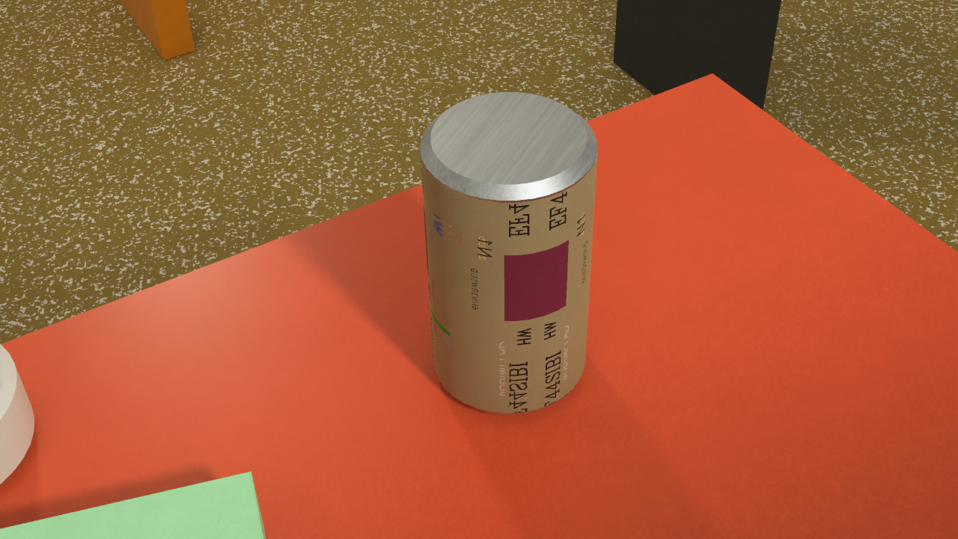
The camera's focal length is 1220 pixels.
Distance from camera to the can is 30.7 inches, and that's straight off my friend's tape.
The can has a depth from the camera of 30.7 inches.
